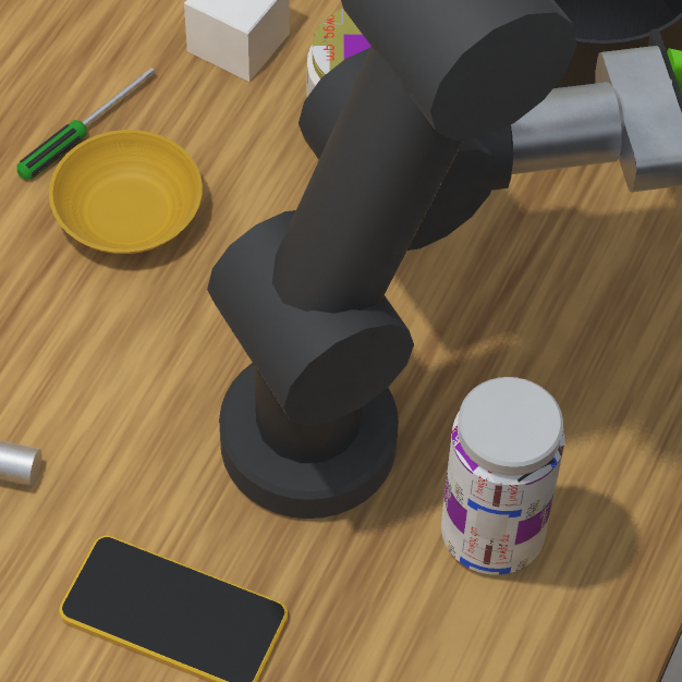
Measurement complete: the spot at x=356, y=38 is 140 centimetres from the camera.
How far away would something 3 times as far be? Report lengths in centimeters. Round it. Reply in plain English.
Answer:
It works out to 420 centimetres.
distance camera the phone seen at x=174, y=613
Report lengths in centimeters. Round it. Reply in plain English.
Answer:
The camera is 127 centimetres from the phone seen at x=174, y=613.
